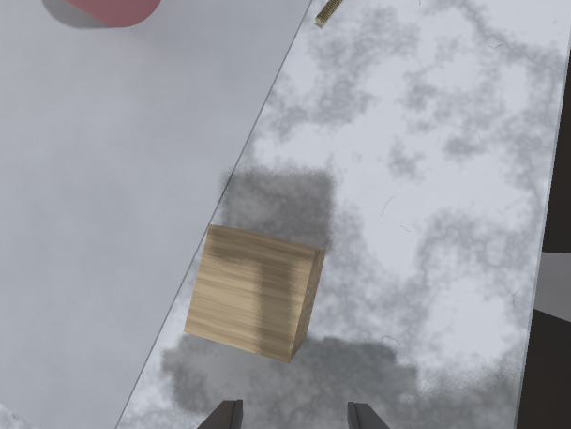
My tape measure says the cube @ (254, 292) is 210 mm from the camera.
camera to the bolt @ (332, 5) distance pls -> 261 mm
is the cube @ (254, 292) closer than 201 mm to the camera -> no
